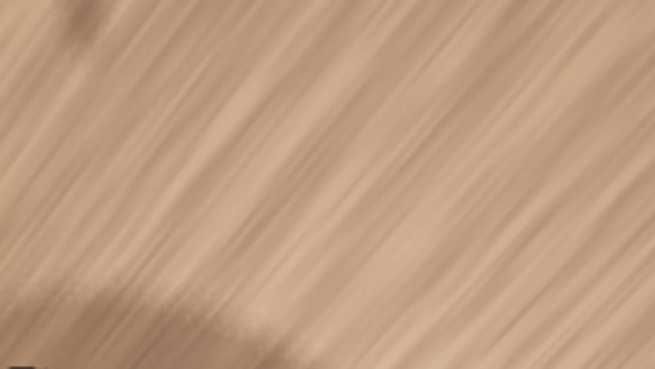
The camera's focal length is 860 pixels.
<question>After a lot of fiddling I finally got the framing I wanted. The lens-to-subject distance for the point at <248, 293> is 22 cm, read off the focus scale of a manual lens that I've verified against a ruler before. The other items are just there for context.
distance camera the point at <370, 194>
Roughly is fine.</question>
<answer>21 cm.</answer>
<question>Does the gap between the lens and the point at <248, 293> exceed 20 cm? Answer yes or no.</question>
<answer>yes</answer>
